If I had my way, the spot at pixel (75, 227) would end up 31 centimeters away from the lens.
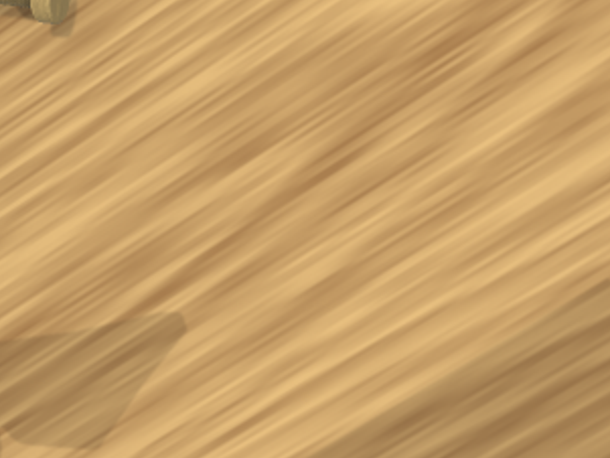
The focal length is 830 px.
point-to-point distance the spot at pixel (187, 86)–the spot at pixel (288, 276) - 6.3 centimeters.
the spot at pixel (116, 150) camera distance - 24 centimeters.
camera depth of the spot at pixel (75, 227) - 24 centimeters.
